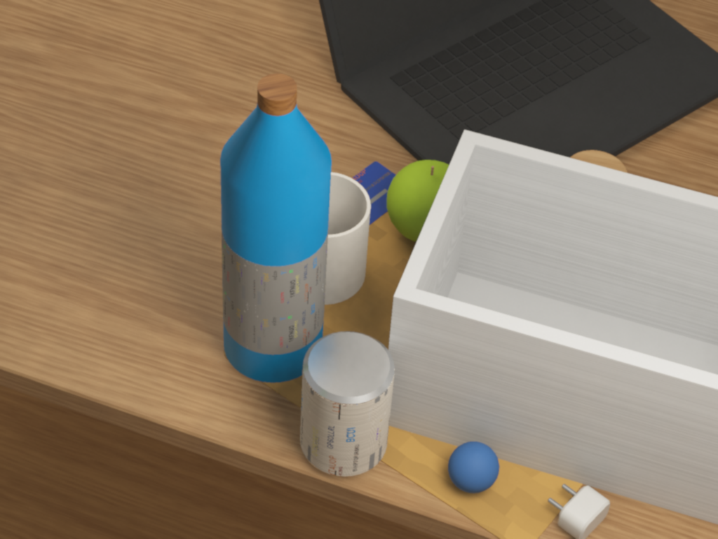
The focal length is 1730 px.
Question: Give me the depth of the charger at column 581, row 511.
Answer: about 141 cm

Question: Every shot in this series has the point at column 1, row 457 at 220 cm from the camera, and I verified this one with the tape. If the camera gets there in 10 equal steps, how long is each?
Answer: 22 cm

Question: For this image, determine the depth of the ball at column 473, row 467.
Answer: about 139 cm

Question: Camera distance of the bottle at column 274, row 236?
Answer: about 134 cm

